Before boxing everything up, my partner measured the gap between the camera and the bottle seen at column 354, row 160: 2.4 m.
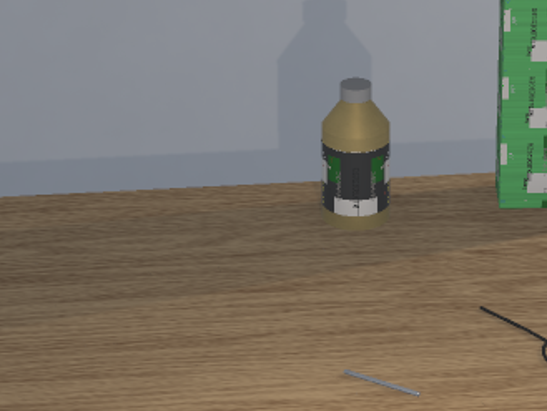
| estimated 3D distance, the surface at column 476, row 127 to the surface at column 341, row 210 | 0.5 m |
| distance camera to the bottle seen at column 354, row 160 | 2.4 m |
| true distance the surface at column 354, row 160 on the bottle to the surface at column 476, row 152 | 0.5 m |
